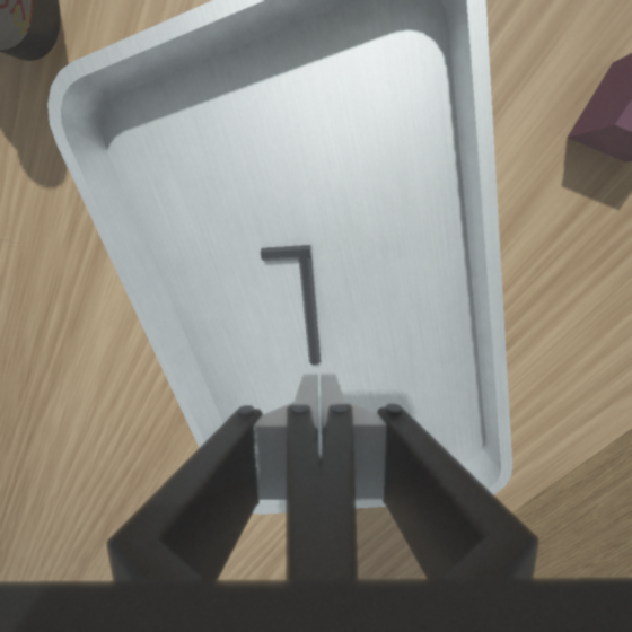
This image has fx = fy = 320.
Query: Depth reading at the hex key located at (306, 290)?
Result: 7.5 inches
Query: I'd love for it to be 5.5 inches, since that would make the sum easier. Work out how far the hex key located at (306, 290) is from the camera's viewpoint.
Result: 7.5 inches
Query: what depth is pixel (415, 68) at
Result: 5.9 inches
